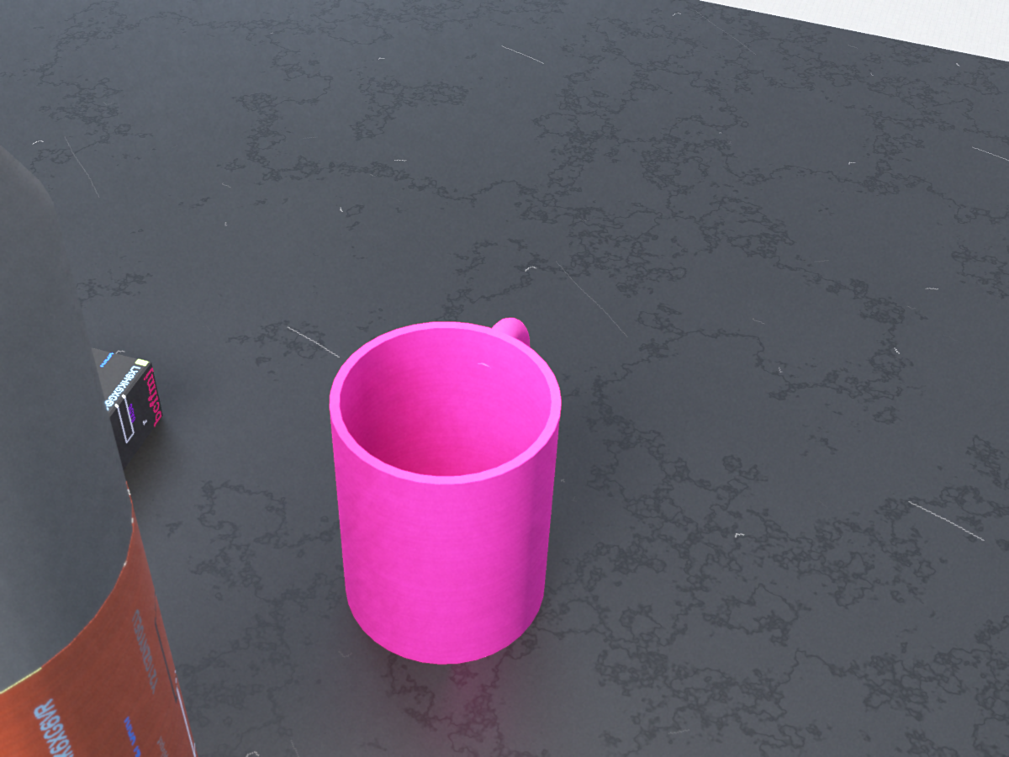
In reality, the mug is 0.069 m wide.
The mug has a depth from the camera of 0.387 m.
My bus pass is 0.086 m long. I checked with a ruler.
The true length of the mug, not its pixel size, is 0.117 m.
